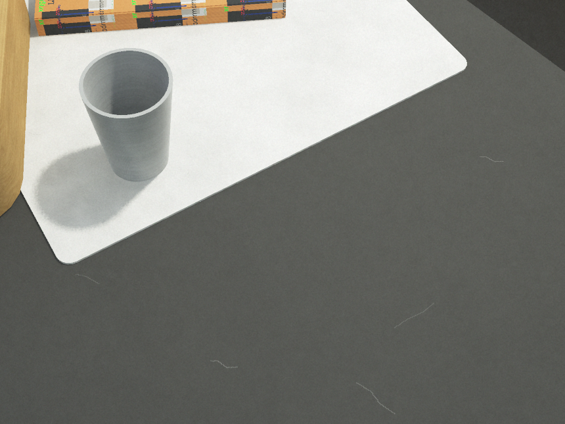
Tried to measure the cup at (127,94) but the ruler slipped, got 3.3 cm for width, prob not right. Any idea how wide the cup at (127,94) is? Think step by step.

Depth ≈ 64.9 cm
Endpoints: (89, 115), (170, 115)
Apparent size = 170 − 89 = 81 px
Focal length ≈ 880 px
Actual size = depth × apparent size / focal length = 64.9 × 81 / 880 = 6.0 cm
